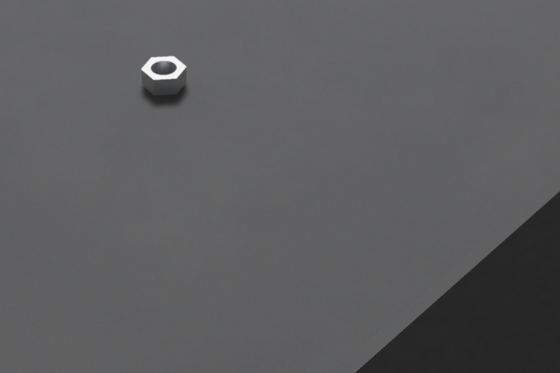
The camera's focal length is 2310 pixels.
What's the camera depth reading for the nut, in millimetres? 569
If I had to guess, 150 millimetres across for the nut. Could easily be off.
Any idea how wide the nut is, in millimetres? 11
